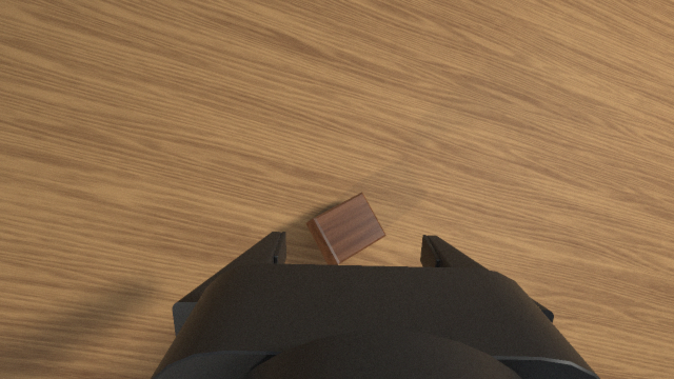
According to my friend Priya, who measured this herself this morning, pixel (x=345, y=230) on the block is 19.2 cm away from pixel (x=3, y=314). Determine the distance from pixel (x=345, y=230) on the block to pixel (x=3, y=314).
19.2 cm
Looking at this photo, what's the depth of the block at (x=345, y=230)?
About 22.9 cm
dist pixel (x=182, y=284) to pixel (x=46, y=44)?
About 17.5 cm
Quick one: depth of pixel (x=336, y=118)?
About 27.5 cm
